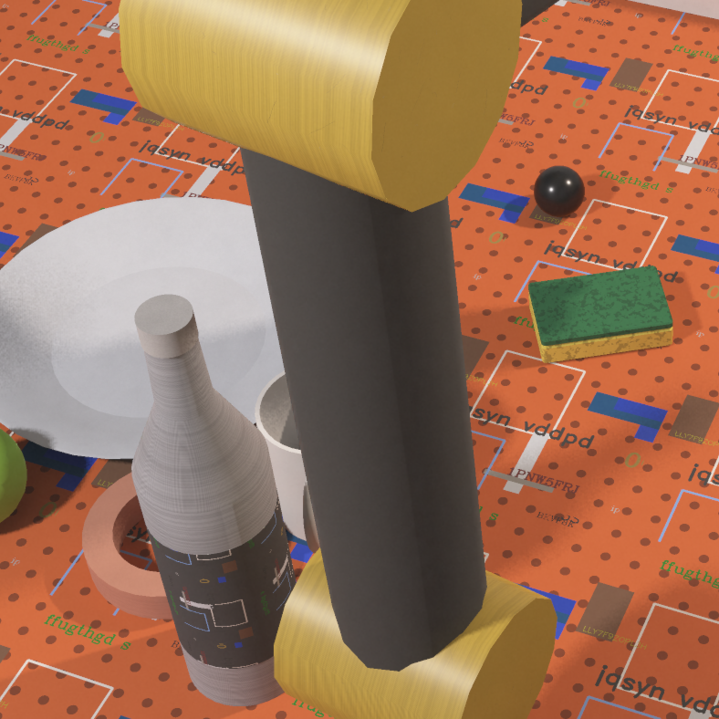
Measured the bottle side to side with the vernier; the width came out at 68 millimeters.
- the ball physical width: 36 millimeters
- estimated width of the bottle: 68 millimeters
